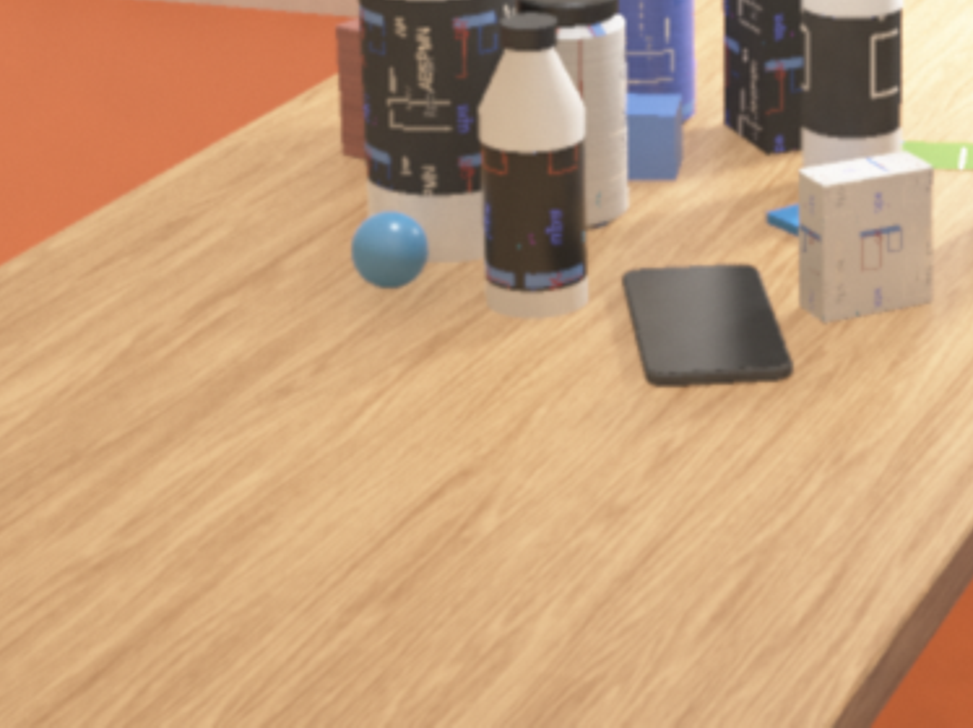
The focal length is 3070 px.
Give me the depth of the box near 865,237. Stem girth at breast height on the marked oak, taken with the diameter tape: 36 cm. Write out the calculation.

Actual size ≈ 7.3 cm
Opposite edges: (799, 236), (932, 236)
Apparent size = 932 − 799 = 133 px
Distance = focal length × actual size / apparent size = 3070 × 7.3 / 133 = 168.5 cm
